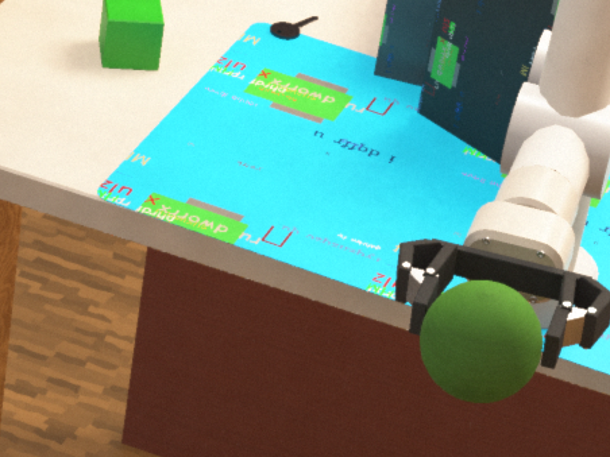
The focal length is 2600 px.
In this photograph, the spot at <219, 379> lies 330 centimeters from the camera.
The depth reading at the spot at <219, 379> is 330 centimeters.
